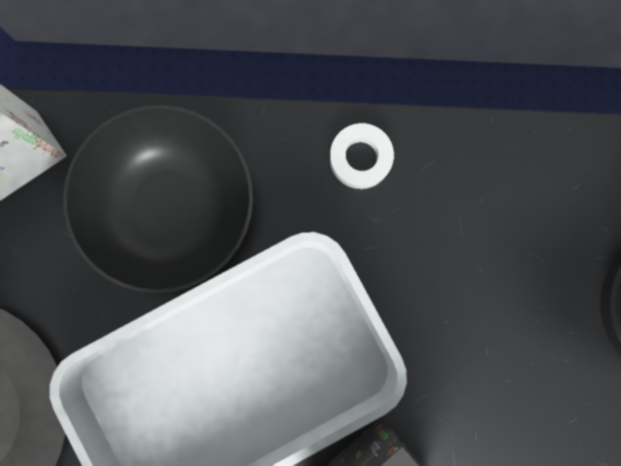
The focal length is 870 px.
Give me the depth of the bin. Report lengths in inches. Roughly 32.3 inches from the viewpoint.
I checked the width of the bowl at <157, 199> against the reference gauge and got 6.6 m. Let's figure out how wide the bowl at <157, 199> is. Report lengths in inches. About 6.6 inches, going by the photo. Is 6.6 m a typo?
